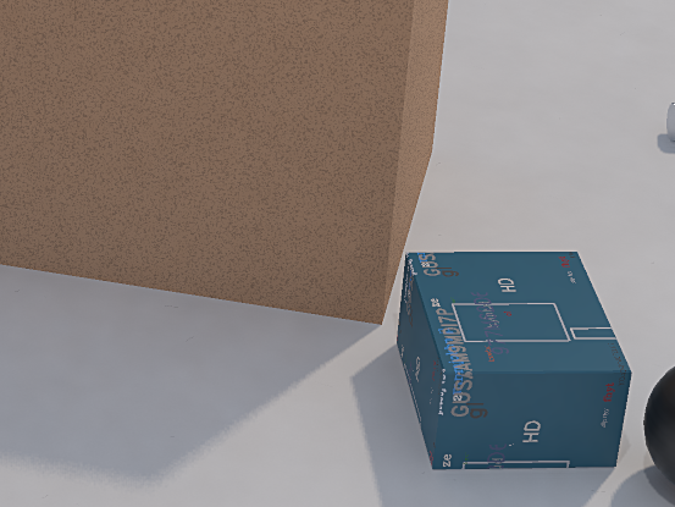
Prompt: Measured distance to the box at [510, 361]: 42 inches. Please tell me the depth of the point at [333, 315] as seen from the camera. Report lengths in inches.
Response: roughly 47.4 inches

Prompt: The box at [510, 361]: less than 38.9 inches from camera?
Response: no

